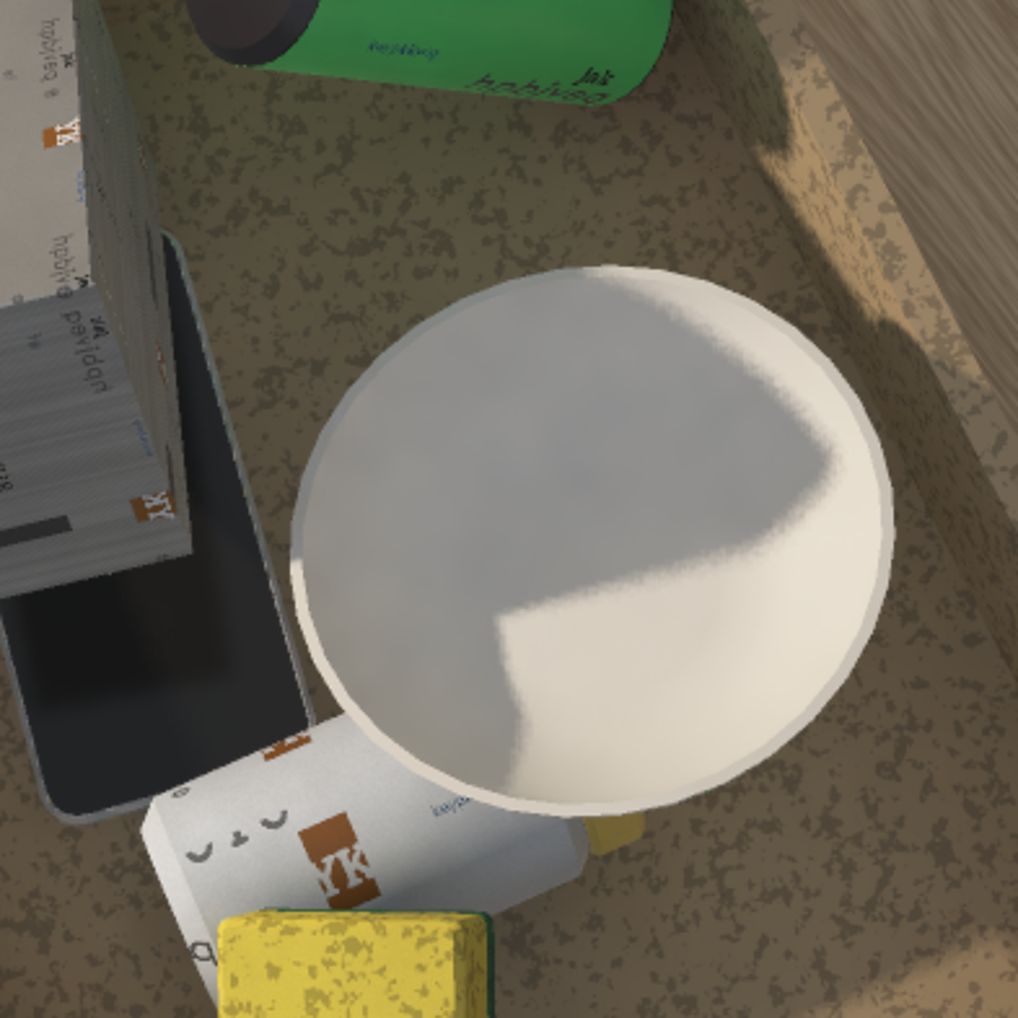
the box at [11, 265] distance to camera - 72.9 cm.
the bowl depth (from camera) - 80.9 cm.
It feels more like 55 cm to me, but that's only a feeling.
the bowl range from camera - 80.9 cm.
